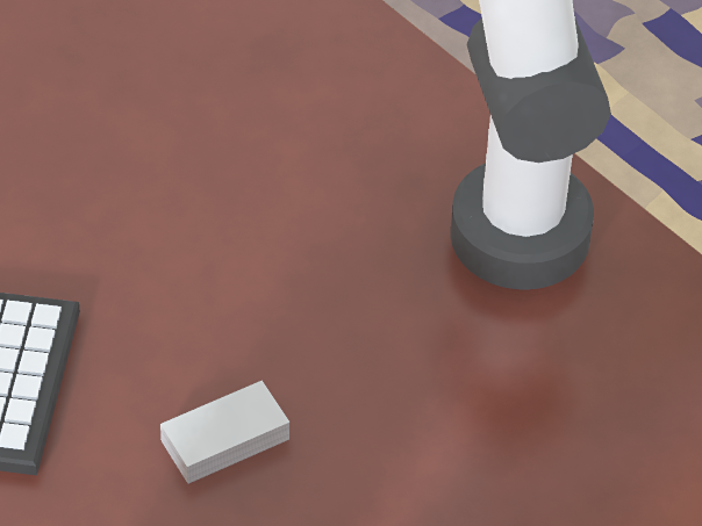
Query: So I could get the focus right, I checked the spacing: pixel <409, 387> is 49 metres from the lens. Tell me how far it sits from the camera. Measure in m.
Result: 49 metres can't be right. It looks like about 1.58 metres.
